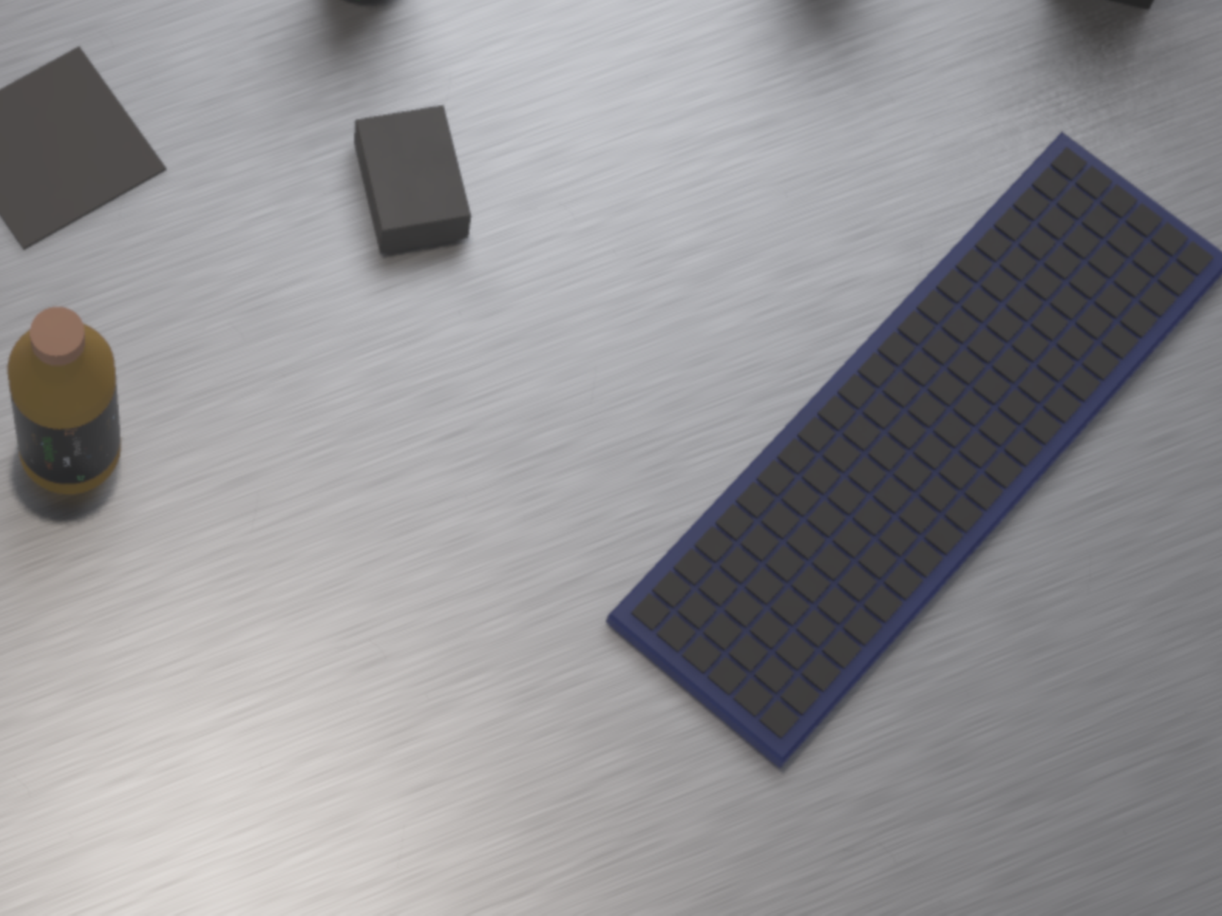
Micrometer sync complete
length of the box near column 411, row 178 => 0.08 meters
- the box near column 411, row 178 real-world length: 0.08 meters
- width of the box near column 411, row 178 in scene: 0.06 meters
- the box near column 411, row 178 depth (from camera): 1.96 meters
